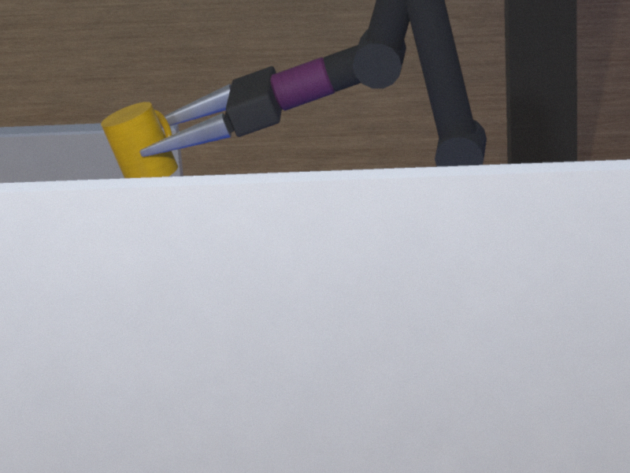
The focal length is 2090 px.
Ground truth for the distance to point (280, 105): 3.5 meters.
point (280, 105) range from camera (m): 3.5
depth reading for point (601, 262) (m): 2.3
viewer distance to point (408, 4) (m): 3.37
